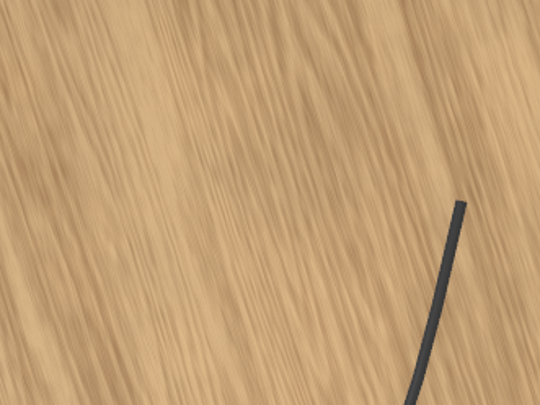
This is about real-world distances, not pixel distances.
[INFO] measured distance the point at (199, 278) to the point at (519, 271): 15.5 centimetres
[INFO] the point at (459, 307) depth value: 24.8 centimetres
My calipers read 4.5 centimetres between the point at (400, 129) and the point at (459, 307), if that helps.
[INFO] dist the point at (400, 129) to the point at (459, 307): 4.5 centimetres
